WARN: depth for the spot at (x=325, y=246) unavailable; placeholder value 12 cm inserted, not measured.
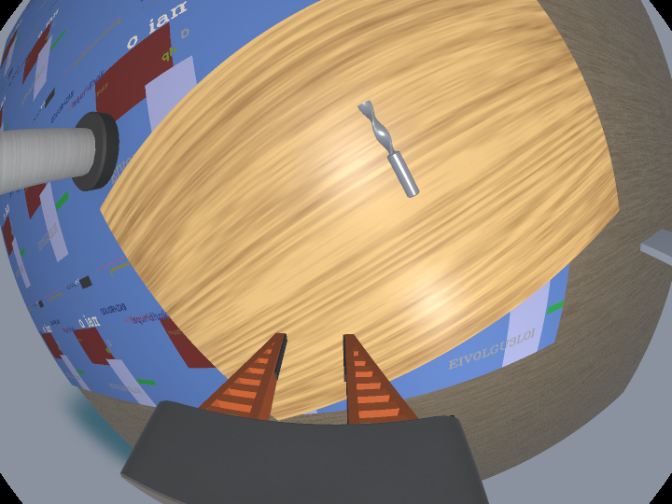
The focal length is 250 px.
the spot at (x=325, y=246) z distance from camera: 20.4 cm
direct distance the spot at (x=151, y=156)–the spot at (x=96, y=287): 21.7 cm
